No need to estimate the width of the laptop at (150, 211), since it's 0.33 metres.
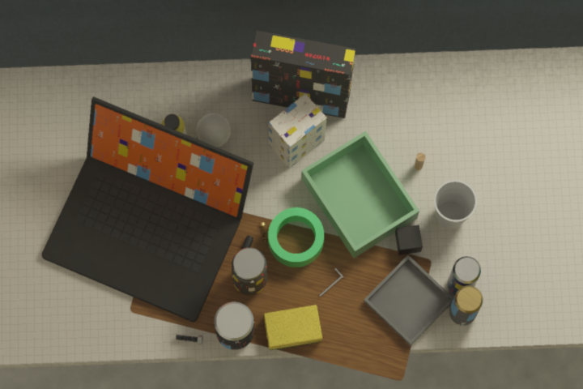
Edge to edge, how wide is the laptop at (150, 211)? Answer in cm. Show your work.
Actual size ≈ 33.0 cm (from the question)
No estimate is needed, so the answer is 33.0 cm.
